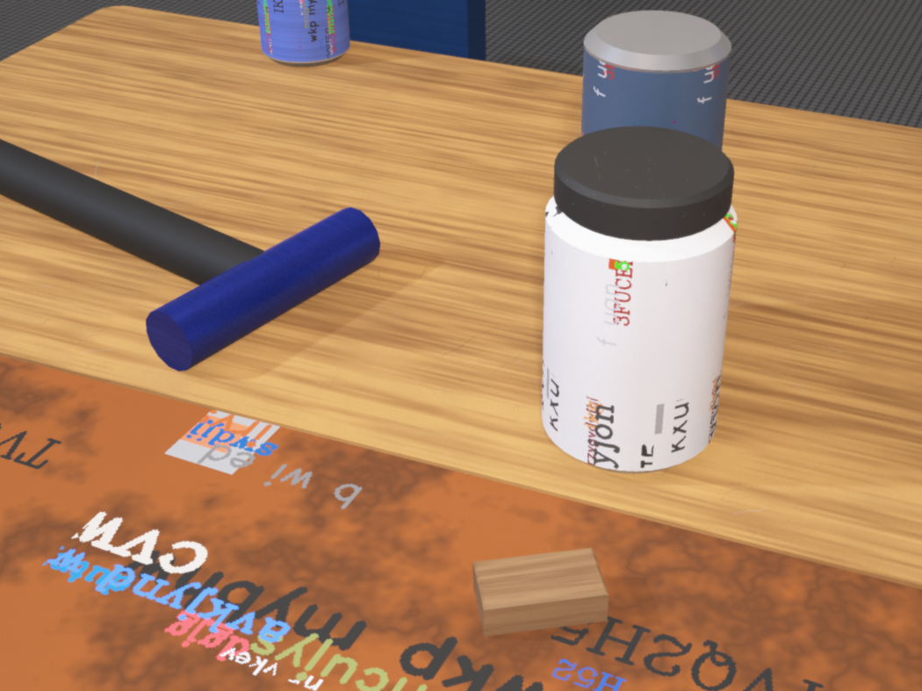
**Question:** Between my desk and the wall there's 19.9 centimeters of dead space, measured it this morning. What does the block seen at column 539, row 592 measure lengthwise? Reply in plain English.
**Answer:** The longest visible dimension of the block seen at column 539, row 592 is 4.1 centimeters.

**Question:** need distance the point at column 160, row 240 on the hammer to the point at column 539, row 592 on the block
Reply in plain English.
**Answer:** The straight-line distance between the point at column 160, row 240 on the hammer and the point at column 539, row 592 on the block is 26.4 centimeters.

